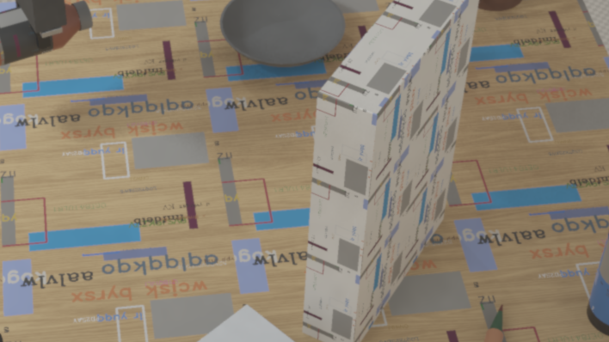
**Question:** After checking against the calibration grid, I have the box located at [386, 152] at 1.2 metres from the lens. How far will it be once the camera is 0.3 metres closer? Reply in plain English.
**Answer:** That comes to 0.9 metres.

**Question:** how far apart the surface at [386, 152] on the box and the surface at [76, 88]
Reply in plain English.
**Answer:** It comes to 0.52 metres.

